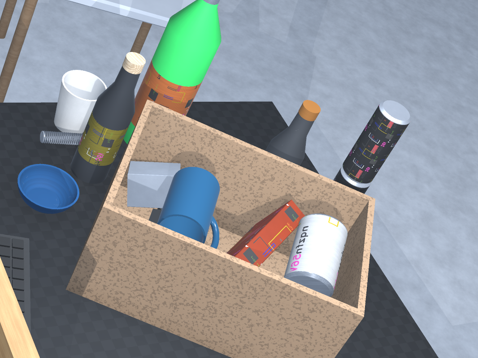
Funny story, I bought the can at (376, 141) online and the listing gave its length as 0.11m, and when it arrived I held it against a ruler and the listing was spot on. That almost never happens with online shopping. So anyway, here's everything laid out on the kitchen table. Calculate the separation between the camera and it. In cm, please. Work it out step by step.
Real size = 11.0 cm (your figure)
Edges: (352, 179), (400, 104)
Size in the image = √((400 − 352)² + (179 − 104)²) = 89 px
Focal length ≈ 1100 px
Distance = focal length × real size ÷ size in the image = 1100 × 11.0 ÷ 89 = 136.0 cm
